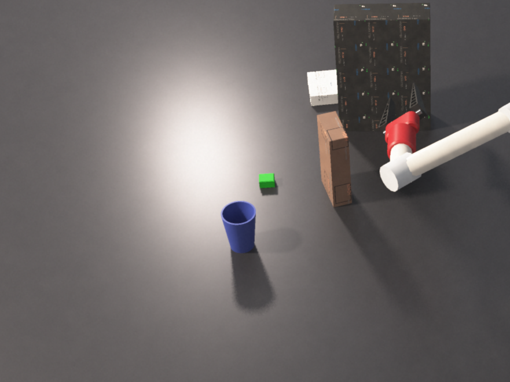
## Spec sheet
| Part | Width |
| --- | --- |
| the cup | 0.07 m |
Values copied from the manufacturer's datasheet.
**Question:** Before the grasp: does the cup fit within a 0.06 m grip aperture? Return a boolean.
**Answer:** False

